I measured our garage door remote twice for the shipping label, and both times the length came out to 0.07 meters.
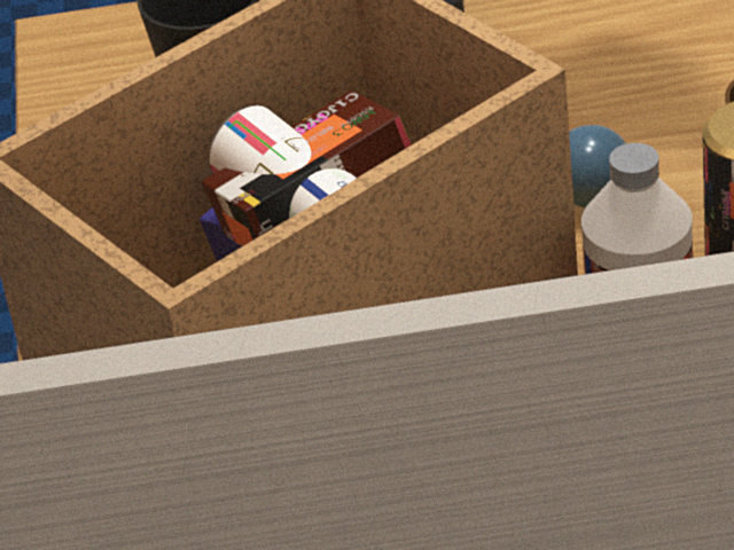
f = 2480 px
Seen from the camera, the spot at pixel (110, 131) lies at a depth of 1.53 meters.
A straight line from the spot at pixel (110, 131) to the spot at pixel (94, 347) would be 0.14 meters long.
